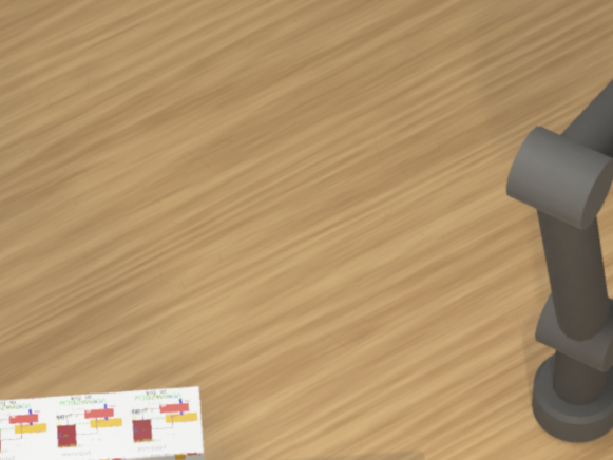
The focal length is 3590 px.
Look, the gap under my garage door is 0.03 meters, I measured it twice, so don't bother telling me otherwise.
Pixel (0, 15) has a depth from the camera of 3.03 meters.
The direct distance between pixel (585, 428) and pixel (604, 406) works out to 0.02 meters.
